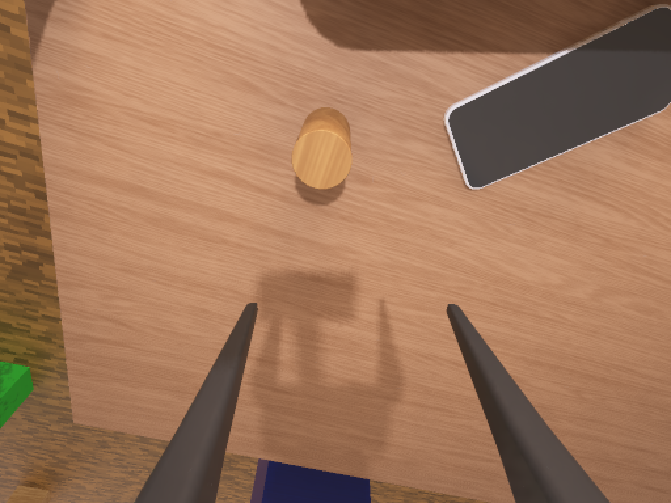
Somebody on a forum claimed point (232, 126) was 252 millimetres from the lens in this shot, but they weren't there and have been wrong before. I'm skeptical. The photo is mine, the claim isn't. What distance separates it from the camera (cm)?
29.6
